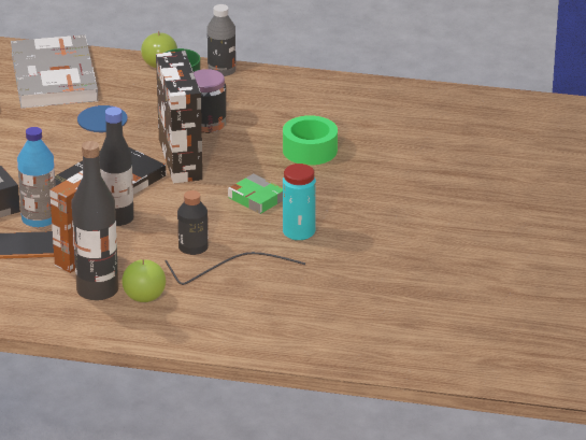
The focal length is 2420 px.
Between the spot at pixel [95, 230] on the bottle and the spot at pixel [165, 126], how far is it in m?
~0.48 m

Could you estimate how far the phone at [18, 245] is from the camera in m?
~4.45 m

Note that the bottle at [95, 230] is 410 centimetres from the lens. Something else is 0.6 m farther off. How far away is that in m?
4.7 m

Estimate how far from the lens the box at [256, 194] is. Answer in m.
~4.42 m

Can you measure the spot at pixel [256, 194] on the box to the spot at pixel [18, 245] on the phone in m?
~0.45 m

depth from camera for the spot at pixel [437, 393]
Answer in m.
~3.96 m

